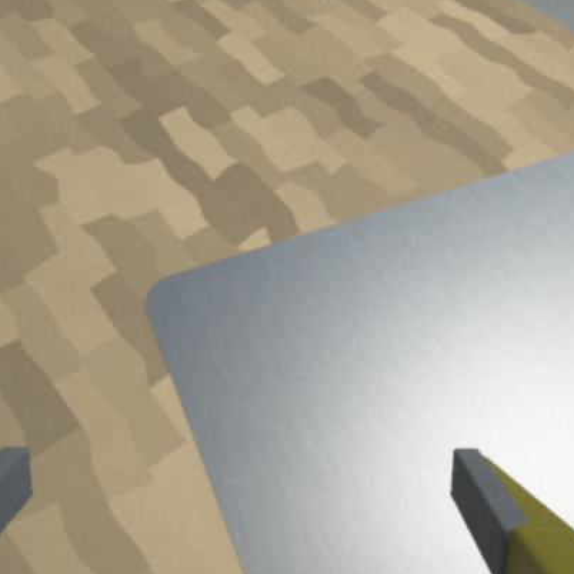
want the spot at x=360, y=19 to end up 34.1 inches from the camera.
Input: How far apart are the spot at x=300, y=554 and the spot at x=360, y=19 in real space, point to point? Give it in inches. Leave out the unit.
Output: 13.5
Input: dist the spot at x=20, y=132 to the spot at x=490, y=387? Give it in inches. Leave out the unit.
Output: 10.7
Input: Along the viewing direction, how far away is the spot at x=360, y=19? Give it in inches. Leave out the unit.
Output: 16.2
